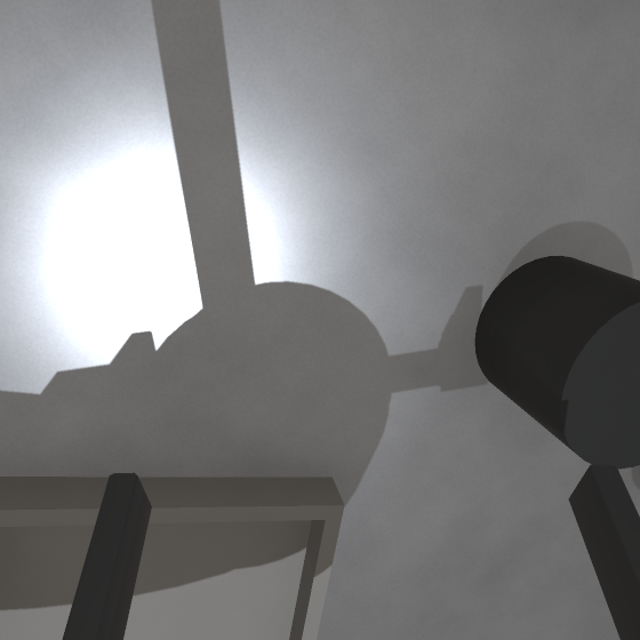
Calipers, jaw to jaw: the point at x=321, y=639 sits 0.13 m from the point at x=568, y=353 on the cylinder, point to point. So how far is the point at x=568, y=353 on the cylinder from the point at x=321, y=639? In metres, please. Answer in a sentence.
I get 0.13 m.
